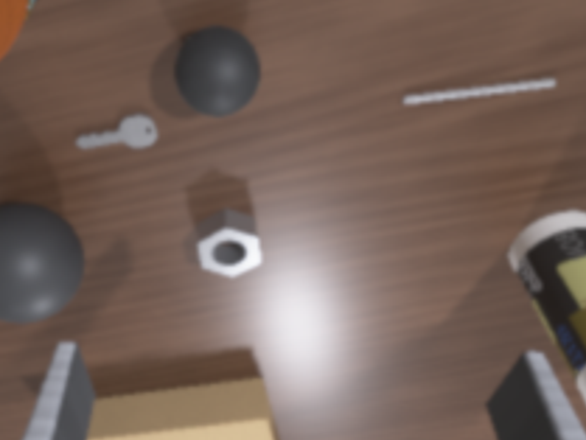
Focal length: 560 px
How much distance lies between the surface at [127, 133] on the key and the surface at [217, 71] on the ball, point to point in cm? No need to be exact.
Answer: 8
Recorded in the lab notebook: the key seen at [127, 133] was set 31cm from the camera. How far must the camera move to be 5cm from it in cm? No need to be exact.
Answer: 26
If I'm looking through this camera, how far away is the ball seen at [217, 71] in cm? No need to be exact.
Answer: 25
